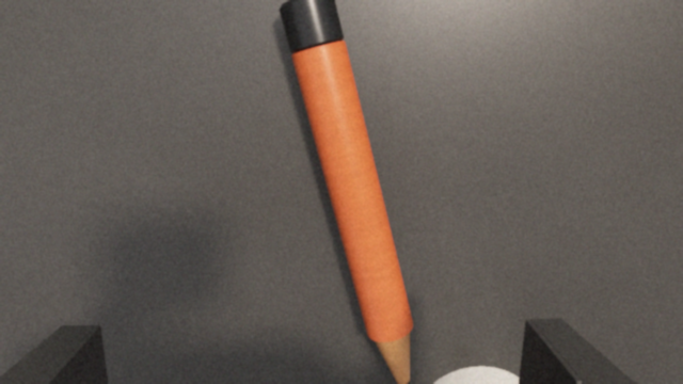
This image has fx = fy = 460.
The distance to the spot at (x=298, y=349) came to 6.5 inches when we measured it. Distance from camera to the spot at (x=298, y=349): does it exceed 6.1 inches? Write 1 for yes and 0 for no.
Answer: 1
